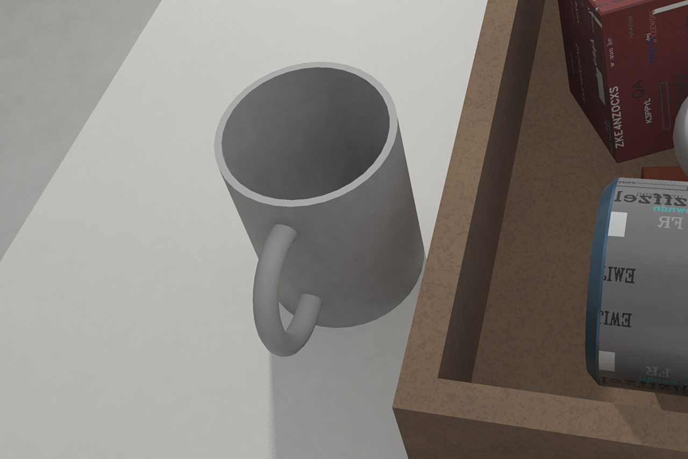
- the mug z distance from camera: 40.4 centimeters
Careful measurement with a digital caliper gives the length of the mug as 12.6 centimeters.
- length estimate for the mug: 12.6 centimeters
